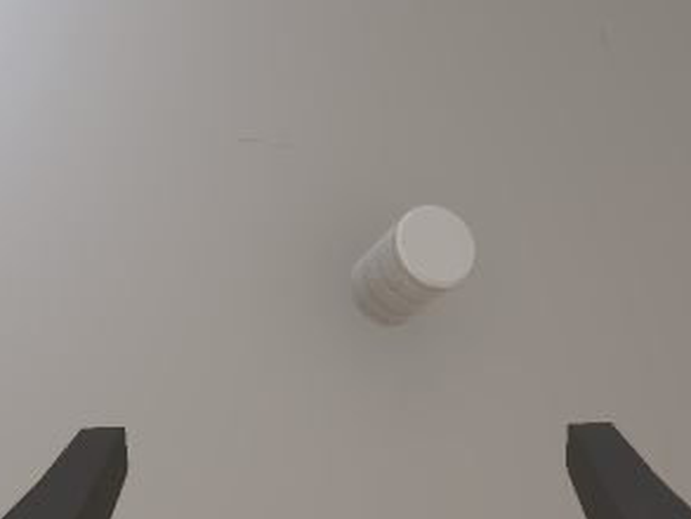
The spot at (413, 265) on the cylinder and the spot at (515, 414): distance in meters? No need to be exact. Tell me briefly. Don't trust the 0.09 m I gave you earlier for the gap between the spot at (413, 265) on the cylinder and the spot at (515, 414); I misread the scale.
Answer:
Around 0.07 m, point to point.
